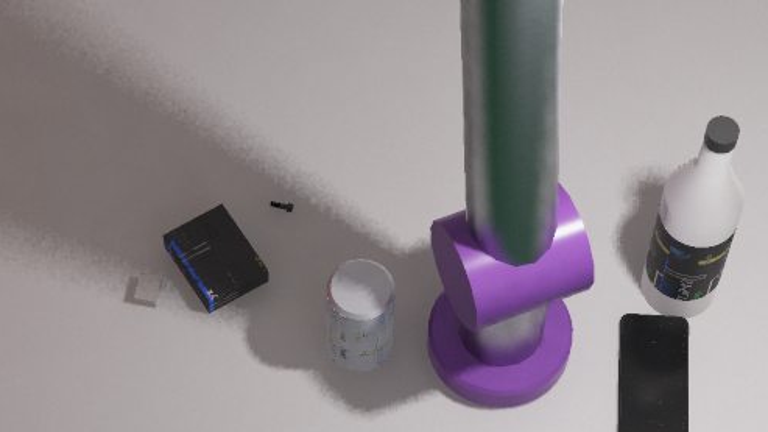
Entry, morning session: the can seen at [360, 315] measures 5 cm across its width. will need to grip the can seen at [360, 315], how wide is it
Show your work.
Real size = 5.0 cm, as given
Answer: 5.0 cm
